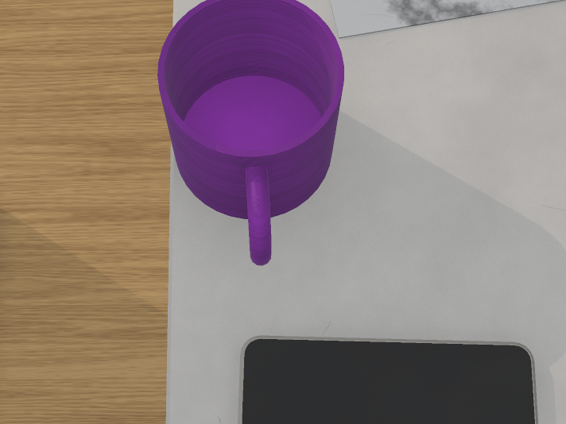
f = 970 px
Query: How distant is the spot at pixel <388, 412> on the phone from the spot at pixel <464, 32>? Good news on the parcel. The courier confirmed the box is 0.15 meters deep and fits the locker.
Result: 0.215 meters
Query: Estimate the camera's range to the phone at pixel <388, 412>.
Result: 0.456 meters
